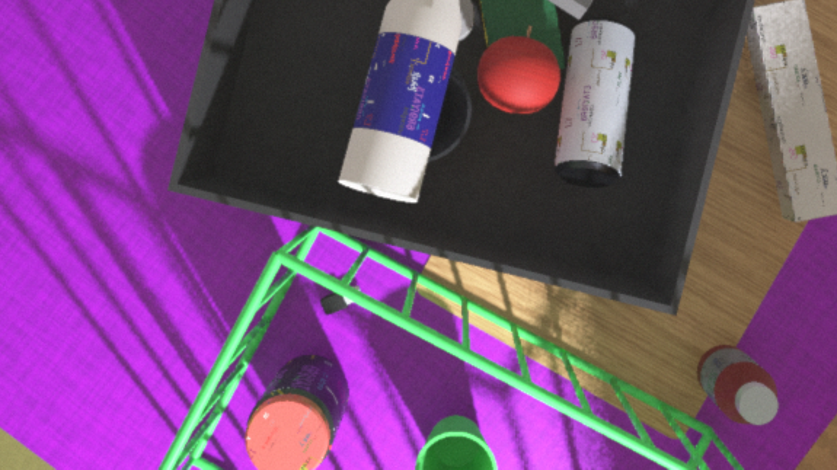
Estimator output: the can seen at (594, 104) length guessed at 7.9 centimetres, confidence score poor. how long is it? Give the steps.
Depth ≈ 86.3 cm
Endpoints: (585, 187), (604, 19)
Size in the image = √((604 - 585)² + (187 - 19)²) = 169 px
Focal length ≈ 1060 px
Real size = depth × size in the image / focal length = 86.3 × 169 / 1060 = 13.8 cm
